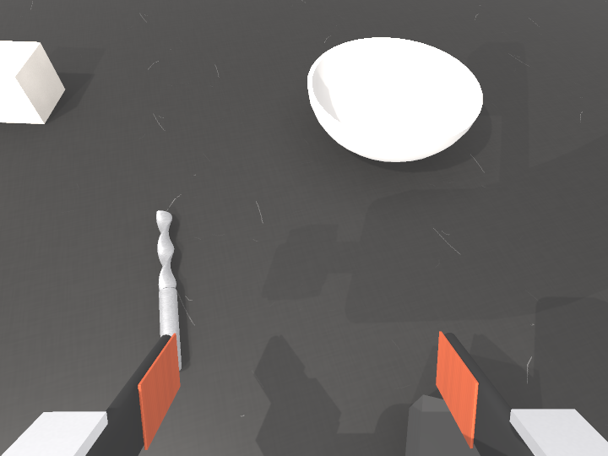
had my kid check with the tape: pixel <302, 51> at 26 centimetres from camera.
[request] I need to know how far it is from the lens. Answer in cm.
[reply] 26 centimetres
